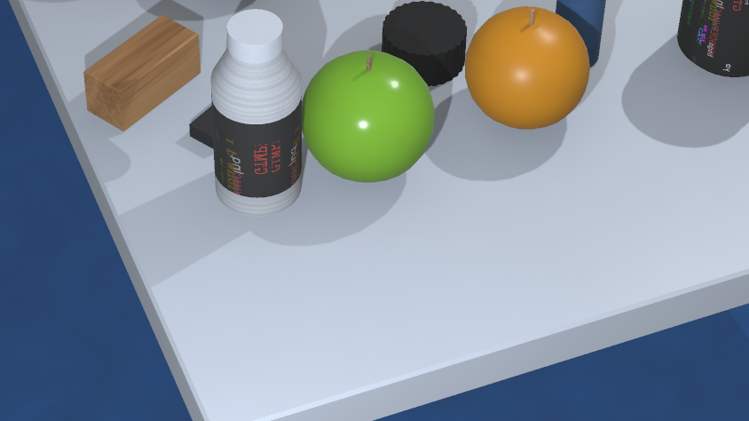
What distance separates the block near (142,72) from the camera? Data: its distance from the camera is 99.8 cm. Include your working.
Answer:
Distance ≈ 99.8 cm (your figure)
No estimate is needed, so the answer is 99.8 cm.
